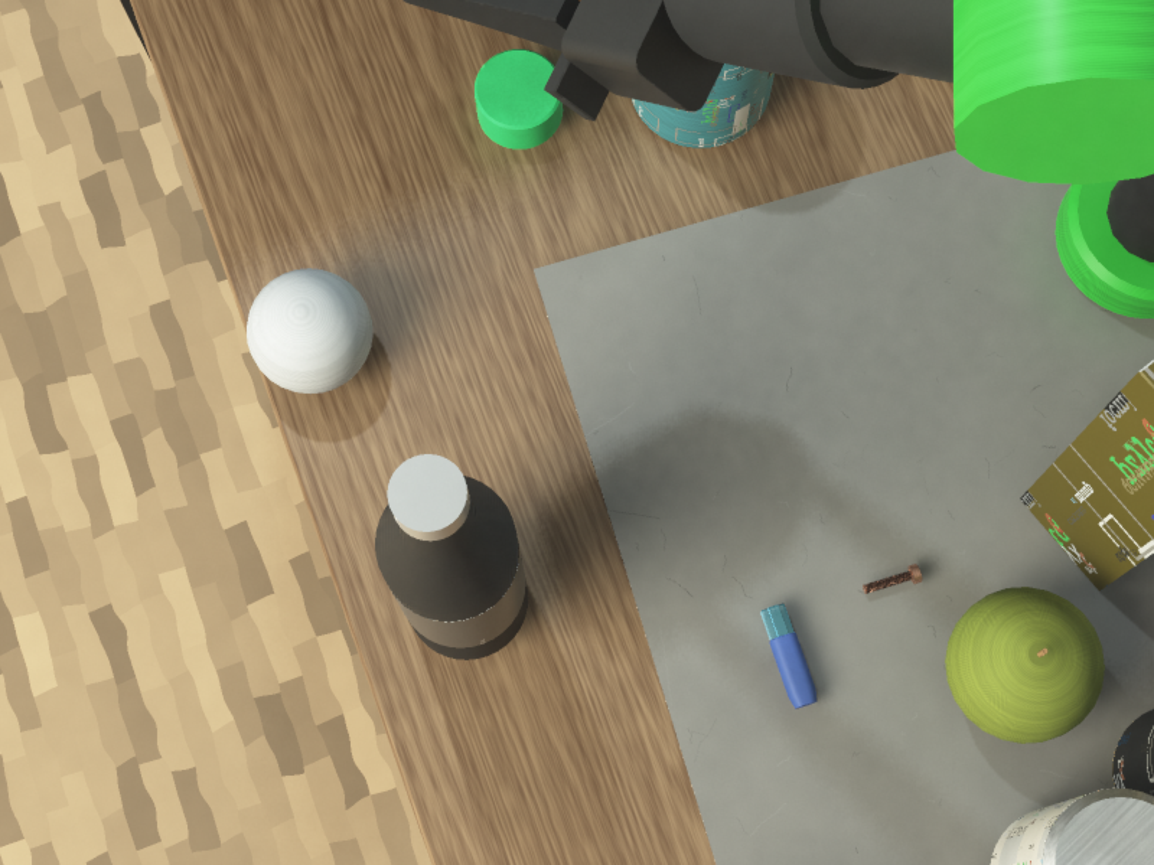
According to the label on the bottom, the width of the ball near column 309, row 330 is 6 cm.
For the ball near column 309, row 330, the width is 6 cm.
